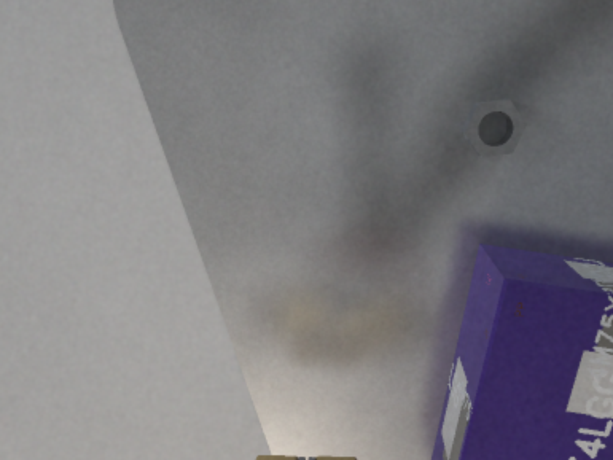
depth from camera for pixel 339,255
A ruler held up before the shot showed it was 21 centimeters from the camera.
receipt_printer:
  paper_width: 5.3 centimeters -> Depth: 21 centimeters.
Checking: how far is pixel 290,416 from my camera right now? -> That's 22.5 centimeters.
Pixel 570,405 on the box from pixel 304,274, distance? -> Straight line: 9.1 centimeters.
